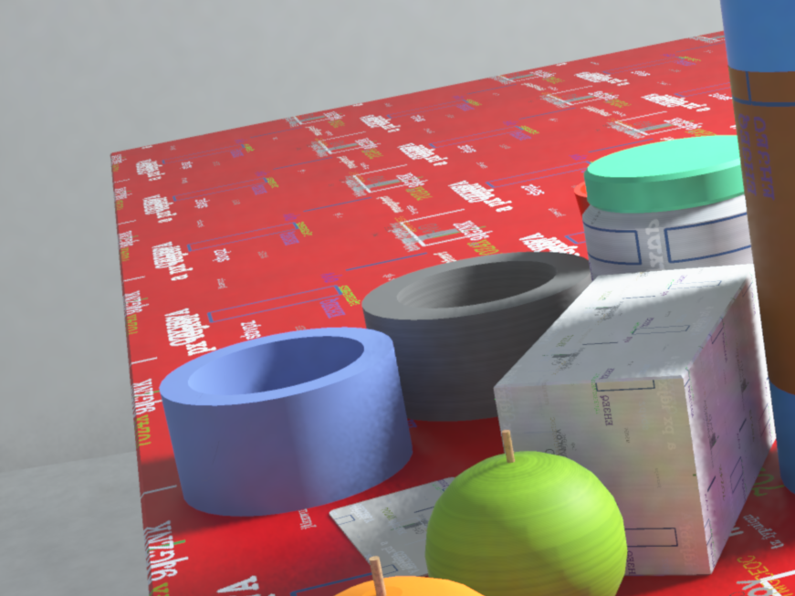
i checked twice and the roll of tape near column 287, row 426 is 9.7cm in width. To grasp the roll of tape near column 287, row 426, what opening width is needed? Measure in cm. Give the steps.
Physical size = 9.7 cm (as stated)
Answer: 9.7 cm
